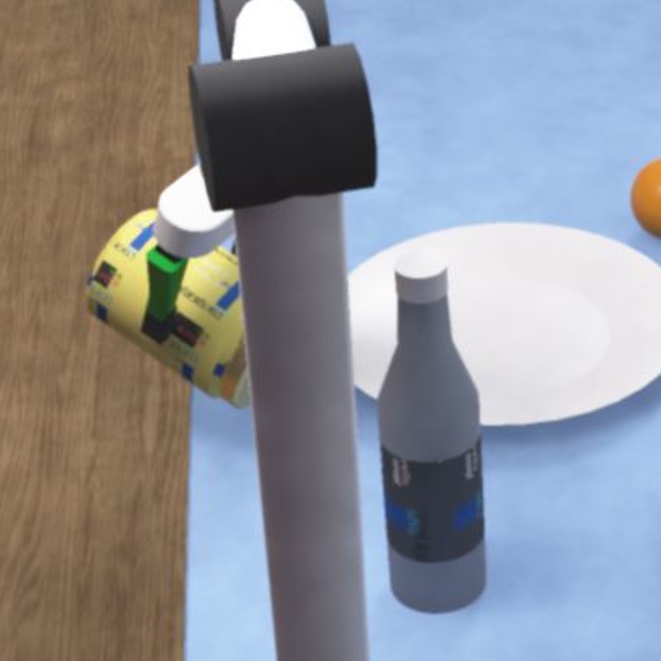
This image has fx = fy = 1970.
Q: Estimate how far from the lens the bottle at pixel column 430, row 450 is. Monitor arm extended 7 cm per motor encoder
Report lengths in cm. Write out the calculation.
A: Actual span ~ 5.8 cm
Endpoints: (380, 434), (480, 429)
Span in the image = sqrt((480 - 380)**2 + (434 - 429)**2) = 100 px
Depth = focal length * actual span / span in the image = 1970 * 5.8 / 100 = 114.3 cm
